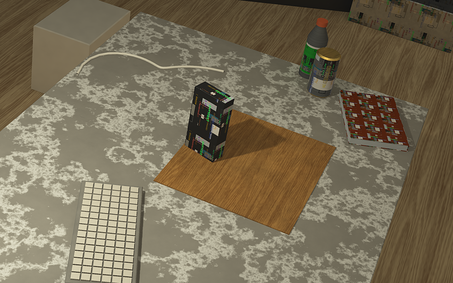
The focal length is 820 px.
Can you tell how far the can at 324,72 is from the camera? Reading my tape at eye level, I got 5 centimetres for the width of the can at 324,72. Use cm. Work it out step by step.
Actual size = 5.0 cm (given)
Edges: (311, 69), (335, 75)
Apparent size = √((335 − 311)² + (75 − 69)²) = 25 px
Distance = focal length × actual size / apparent size = 820 × 5.0 / 25 = 164.0 cm
